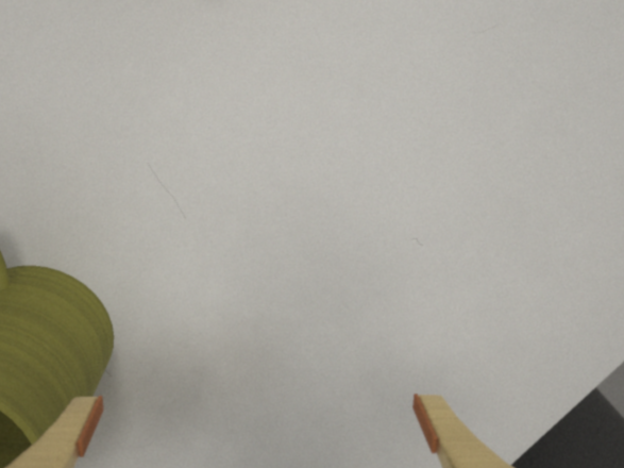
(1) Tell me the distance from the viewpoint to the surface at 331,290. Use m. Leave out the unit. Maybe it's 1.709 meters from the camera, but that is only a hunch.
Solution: 0.283
